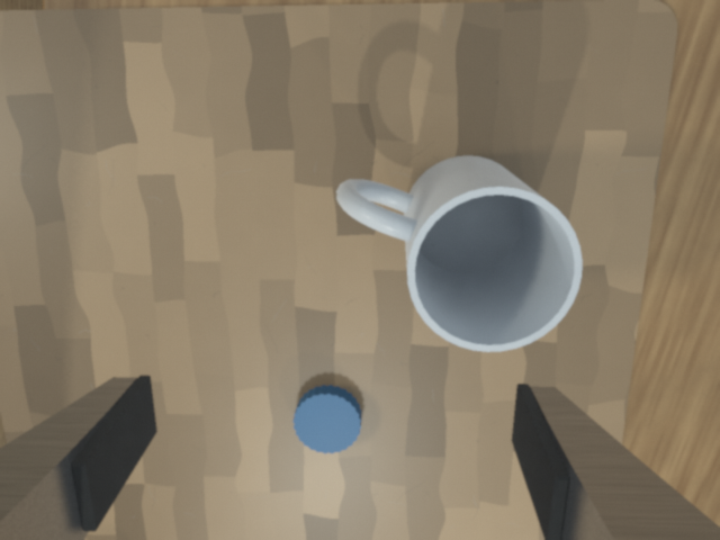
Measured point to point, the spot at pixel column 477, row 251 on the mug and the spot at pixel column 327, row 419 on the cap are 13.6 cm apart.
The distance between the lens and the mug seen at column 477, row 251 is 34.2 cm.
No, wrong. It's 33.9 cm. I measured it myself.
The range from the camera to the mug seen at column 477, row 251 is 33.9 cm.
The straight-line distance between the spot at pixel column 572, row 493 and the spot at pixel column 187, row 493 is 35.8 cm.
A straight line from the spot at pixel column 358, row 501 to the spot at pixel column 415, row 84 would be 26.2 cm long.
